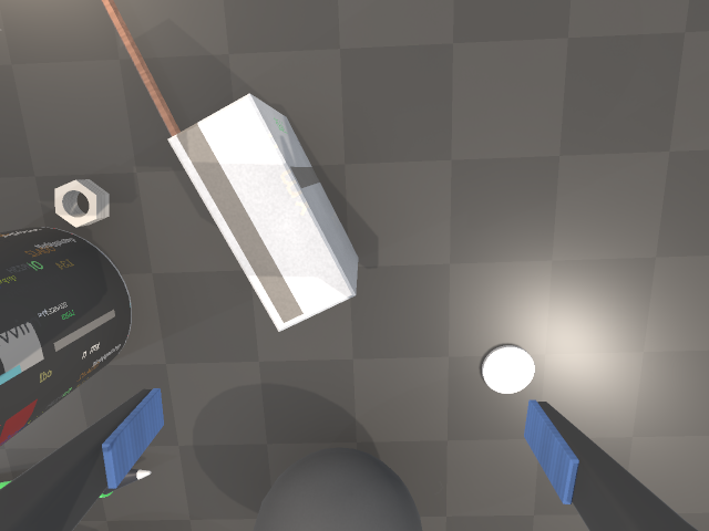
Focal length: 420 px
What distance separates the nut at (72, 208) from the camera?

166 mm

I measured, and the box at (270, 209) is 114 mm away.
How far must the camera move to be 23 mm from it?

91 mm

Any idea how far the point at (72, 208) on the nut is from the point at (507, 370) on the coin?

192 mm

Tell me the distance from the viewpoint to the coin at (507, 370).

180 mm

